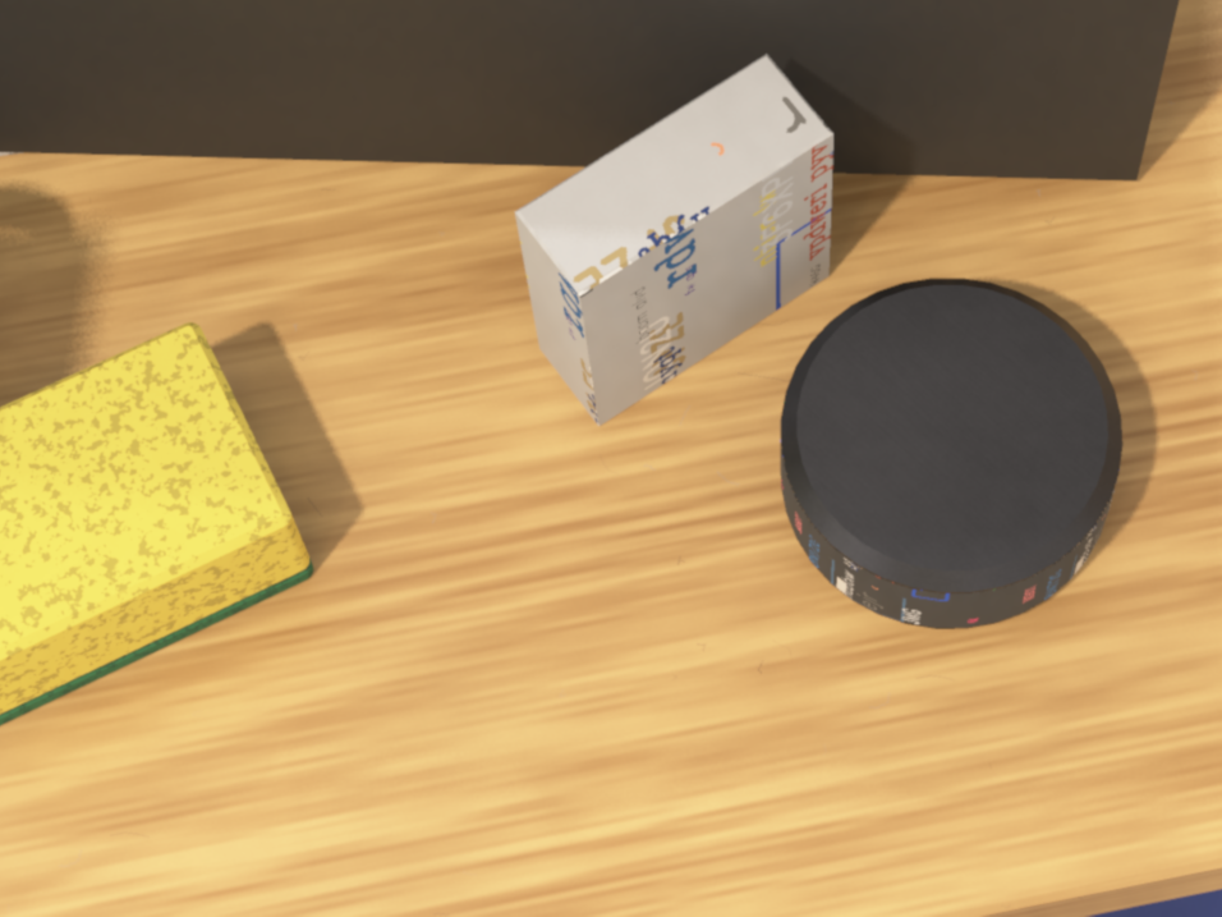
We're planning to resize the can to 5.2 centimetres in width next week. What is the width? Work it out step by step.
Depth ≈ 71.5 cm
Endpoints: (781, 453), (1121, 453)
Size in pixels = 1121 - 781 = 340 px
Focal length ≈ 2900 px
True size = depth × size in pixels / focal length = 71.5 × 340 / 2900 = 8.4 cm
